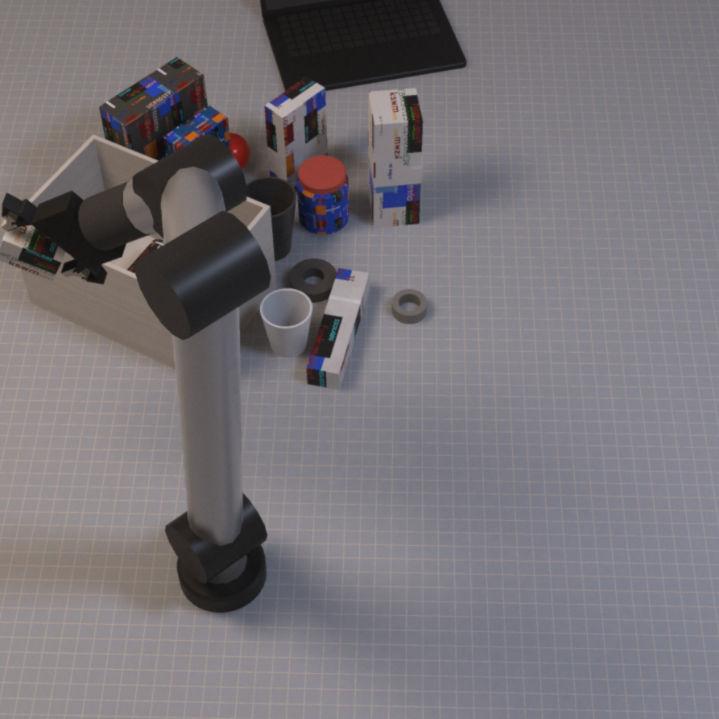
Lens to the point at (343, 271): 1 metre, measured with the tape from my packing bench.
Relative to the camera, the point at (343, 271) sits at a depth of 1 metre.
